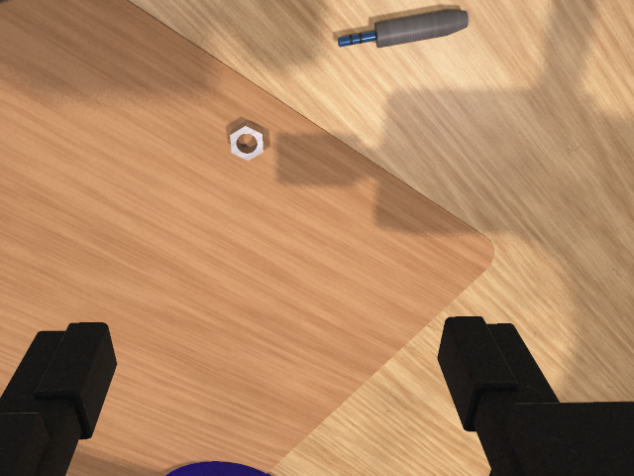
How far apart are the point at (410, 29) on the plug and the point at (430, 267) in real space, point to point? It comes to 11.1 centimetres.
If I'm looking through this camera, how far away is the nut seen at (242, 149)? Depth: 20.8 centimetres.
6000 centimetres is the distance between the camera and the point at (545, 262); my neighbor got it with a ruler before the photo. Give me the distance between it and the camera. About 25.3 centimetres, going by the photo. Is 6000 centimetres a typo?
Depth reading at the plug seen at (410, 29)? It's roughly 18.4 centimetres from the lens.
